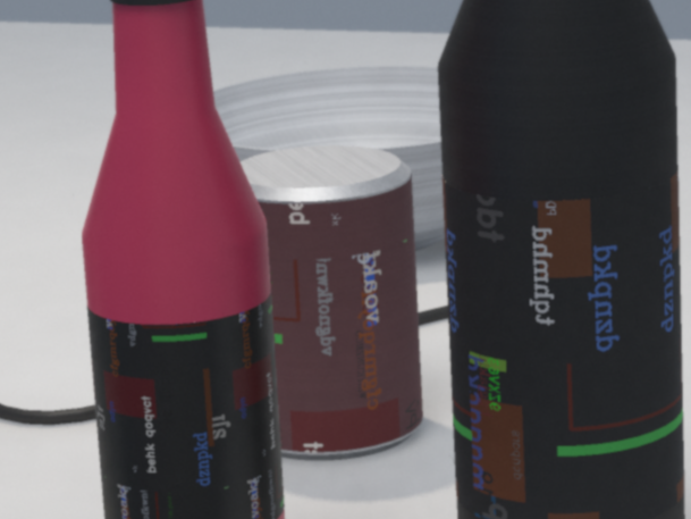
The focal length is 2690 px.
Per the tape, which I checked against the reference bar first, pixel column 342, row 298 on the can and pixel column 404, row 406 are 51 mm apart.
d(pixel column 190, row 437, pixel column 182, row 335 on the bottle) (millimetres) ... 31
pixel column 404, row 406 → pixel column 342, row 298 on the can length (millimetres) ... 51
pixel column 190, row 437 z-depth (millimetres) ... 780
